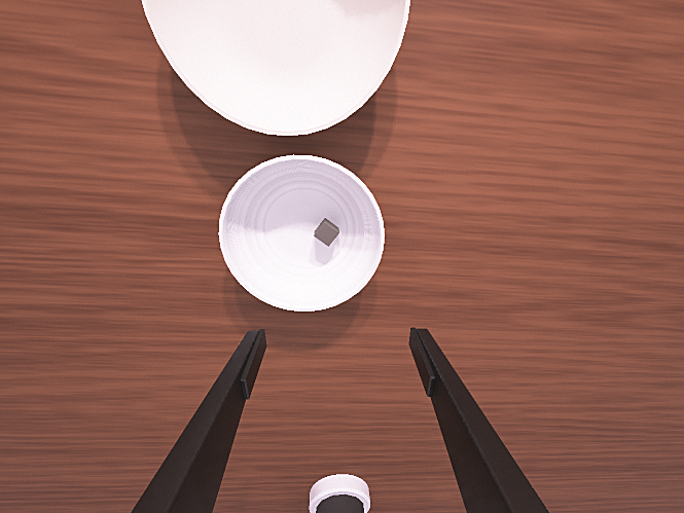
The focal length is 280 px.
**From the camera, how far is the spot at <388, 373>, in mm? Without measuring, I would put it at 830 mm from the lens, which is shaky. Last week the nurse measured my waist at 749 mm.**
343

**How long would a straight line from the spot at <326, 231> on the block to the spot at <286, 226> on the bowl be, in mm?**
41

